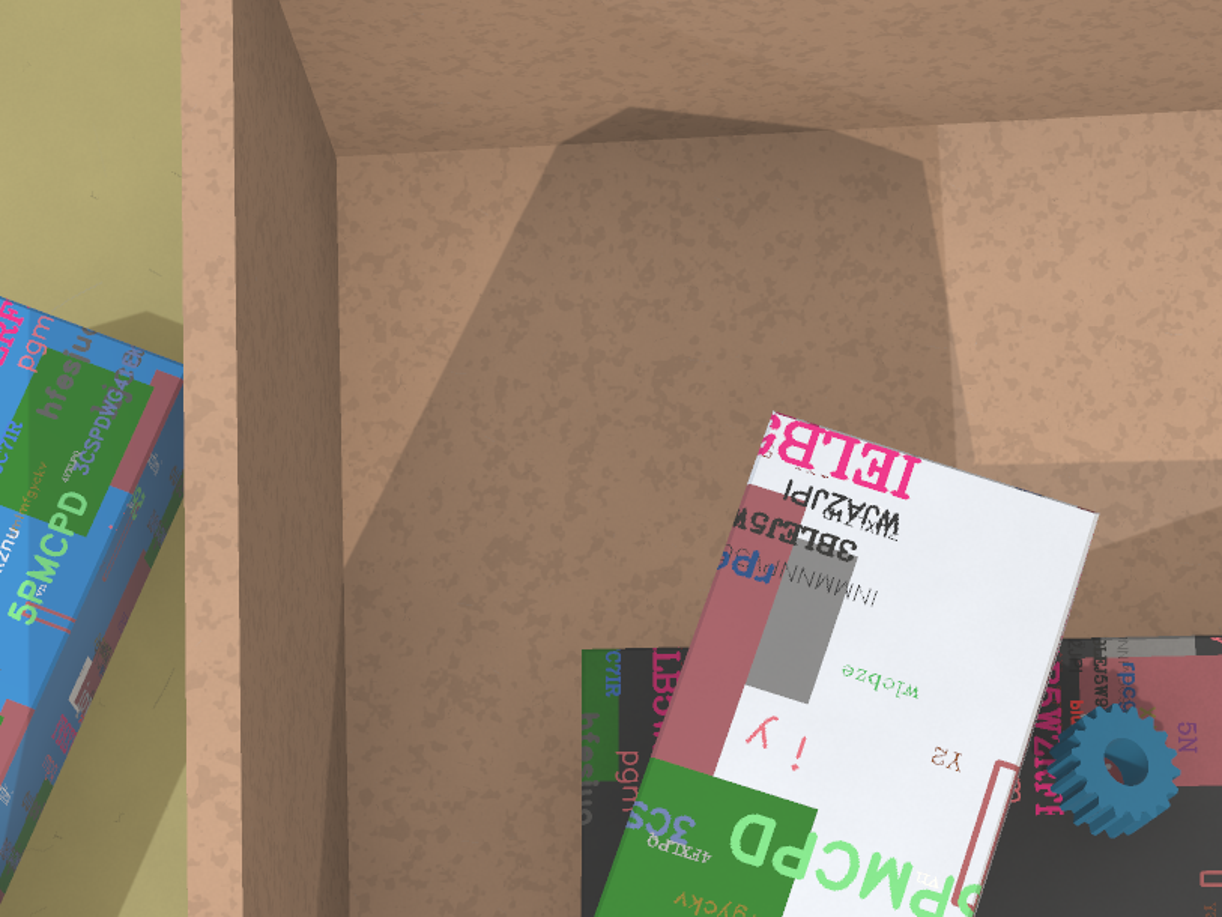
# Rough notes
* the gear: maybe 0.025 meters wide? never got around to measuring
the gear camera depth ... 1.068 meters
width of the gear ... 0.028 meters
